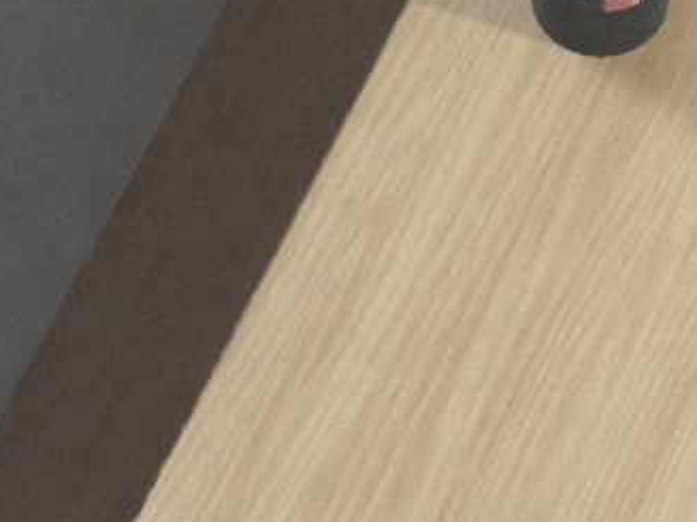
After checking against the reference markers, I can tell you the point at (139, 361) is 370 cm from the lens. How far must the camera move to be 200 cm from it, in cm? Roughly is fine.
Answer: 170
